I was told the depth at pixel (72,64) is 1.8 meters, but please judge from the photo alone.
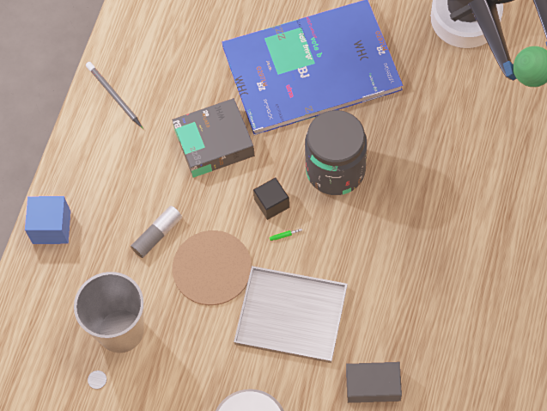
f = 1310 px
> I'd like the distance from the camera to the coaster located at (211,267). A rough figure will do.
Roughly 1.6 meters
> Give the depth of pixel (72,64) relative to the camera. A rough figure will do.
Roughly 2.4 meters
